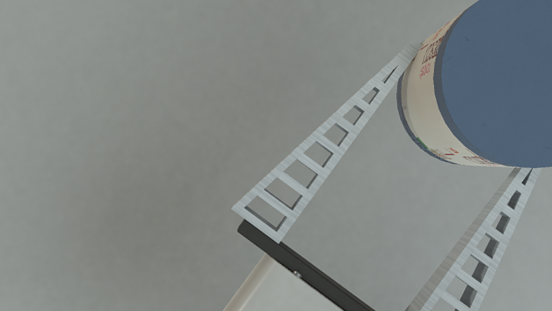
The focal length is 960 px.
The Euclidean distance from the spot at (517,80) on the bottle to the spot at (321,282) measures 11.7 cm.
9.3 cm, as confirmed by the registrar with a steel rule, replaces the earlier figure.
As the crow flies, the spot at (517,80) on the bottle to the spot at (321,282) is 9.3 cm.
